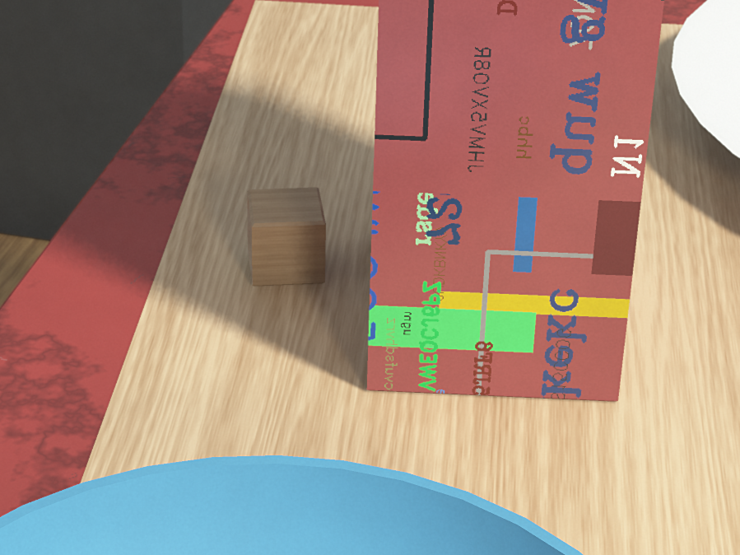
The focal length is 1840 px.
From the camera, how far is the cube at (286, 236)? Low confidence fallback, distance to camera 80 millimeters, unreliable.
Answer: roughly 526 millimeters
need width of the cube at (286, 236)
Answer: roughly 22 millimeters
